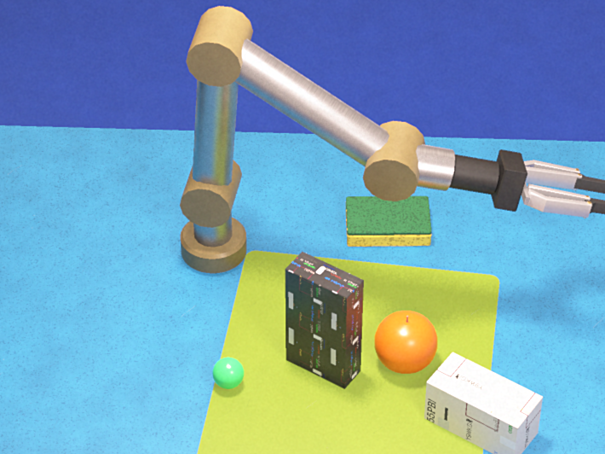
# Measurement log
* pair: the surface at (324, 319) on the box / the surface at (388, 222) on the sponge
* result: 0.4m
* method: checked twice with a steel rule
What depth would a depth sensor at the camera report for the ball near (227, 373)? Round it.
3.1m.
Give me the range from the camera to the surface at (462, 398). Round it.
3m from the camera.
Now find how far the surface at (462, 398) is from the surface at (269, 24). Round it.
It comes to 2.6m.
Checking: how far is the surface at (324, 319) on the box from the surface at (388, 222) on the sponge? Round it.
Straight line: 0.4m.
